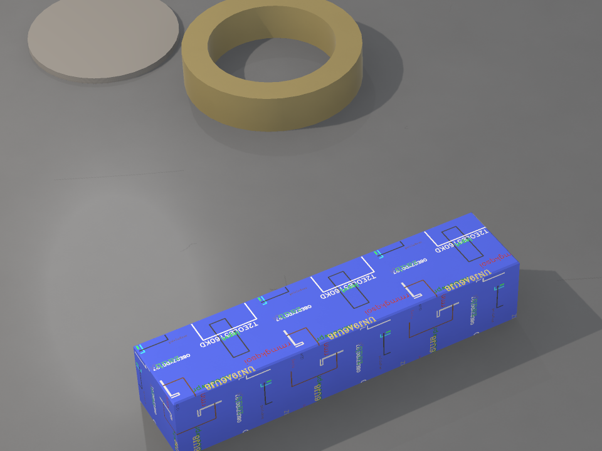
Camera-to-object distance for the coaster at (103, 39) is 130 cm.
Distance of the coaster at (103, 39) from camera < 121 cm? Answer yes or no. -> no
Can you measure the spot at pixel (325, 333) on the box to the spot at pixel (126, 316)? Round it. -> about 14 cm
